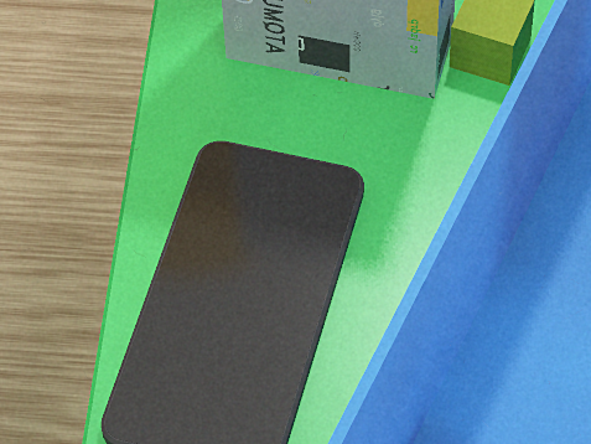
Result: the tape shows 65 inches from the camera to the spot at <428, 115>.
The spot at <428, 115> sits 65 inches from the camera.
